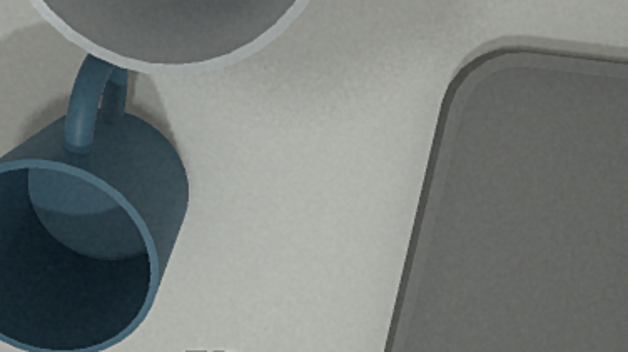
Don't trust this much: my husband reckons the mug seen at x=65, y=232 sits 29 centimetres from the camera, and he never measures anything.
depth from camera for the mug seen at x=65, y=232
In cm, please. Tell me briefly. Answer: Roughly 27.6 centimetres from the viewpoint.
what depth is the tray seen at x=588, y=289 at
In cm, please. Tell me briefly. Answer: Maybe 30.6 centimetres.
